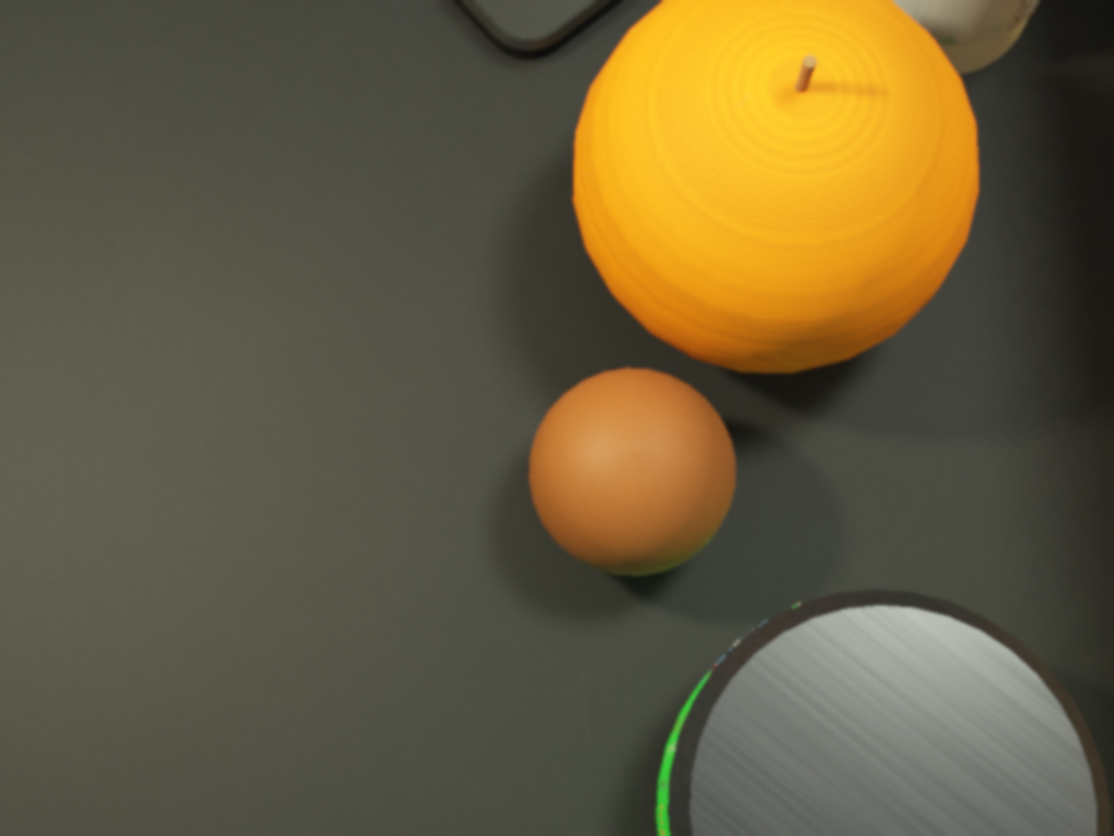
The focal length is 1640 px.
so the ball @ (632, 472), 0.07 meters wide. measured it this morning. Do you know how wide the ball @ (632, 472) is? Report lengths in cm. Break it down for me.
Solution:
Actual size ≈ 7.0 cm (from the question)
There's nothing to calculate: the width is 7.0 cm.
